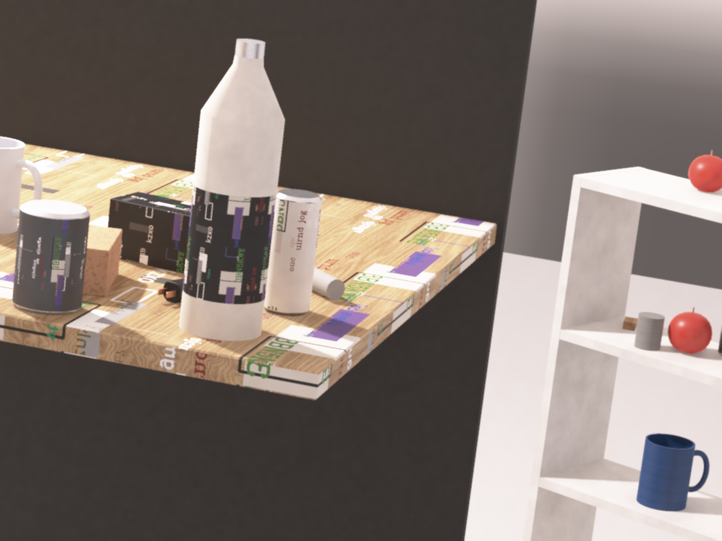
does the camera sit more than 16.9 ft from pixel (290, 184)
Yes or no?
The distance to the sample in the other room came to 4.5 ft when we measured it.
no
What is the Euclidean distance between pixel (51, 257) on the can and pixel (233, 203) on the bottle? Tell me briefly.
About 0.7 ft apart.
